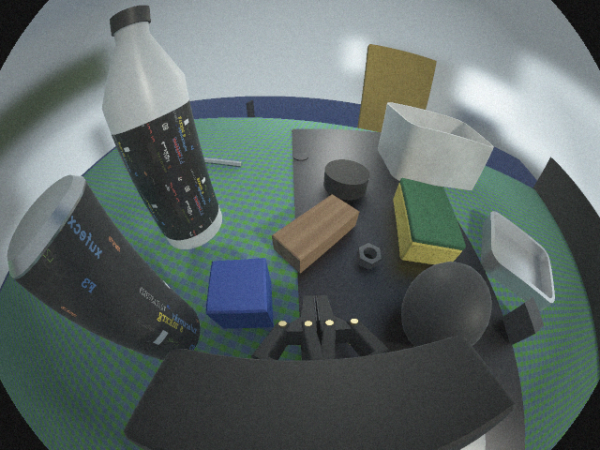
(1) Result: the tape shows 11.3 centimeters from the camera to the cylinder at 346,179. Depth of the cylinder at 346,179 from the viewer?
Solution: The answer is 11.3 centimeters.
